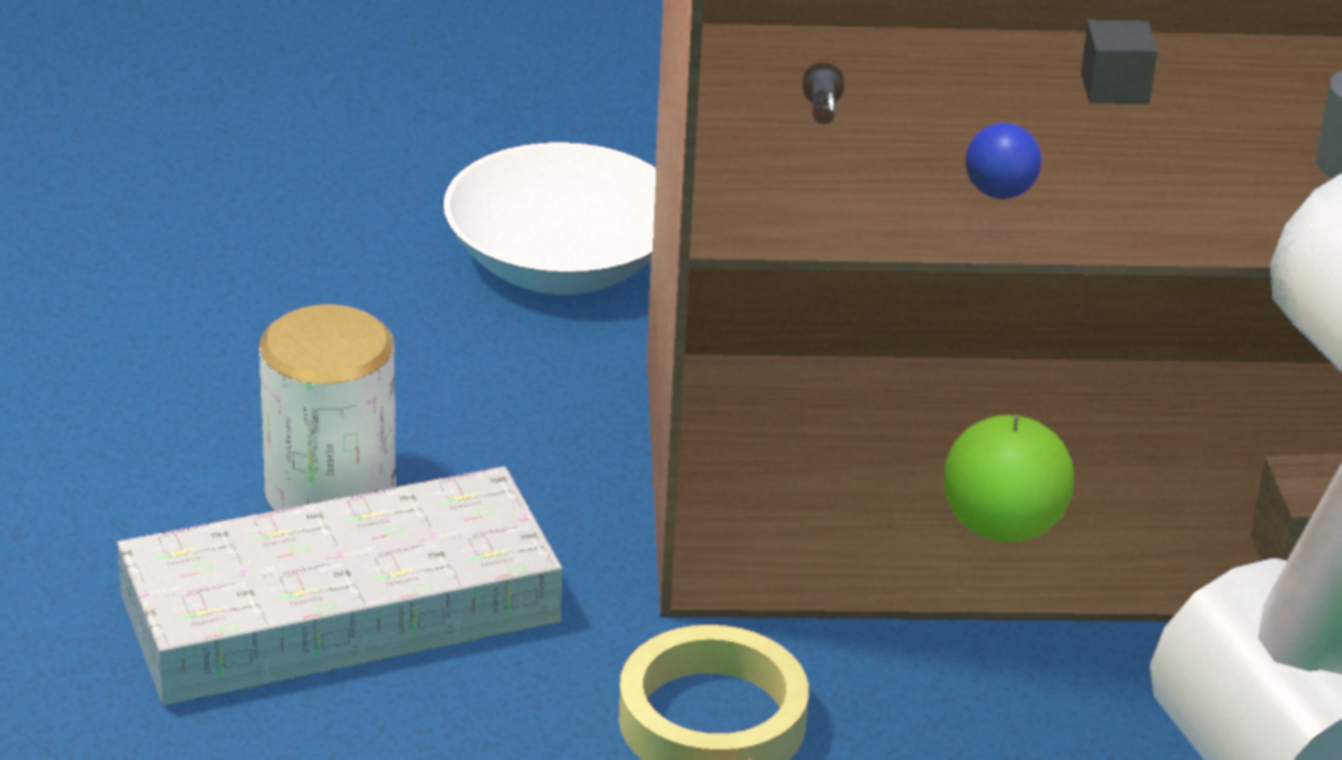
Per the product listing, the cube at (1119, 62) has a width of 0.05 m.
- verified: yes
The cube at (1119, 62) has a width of 0.05 m.
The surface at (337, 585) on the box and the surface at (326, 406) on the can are 0.14 m apart.
